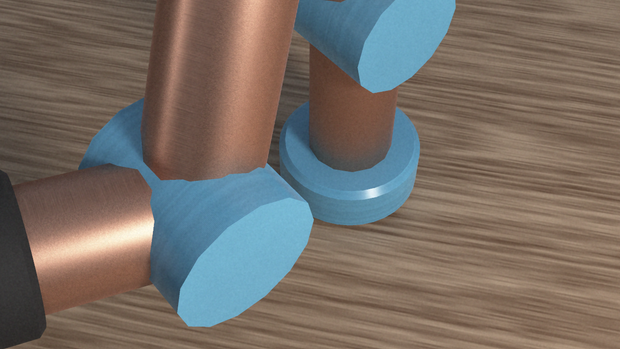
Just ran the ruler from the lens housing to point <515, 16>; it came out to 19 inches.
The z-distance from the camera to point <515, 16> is 19 inches.
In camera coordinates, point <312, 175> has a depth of 14.9 inches.
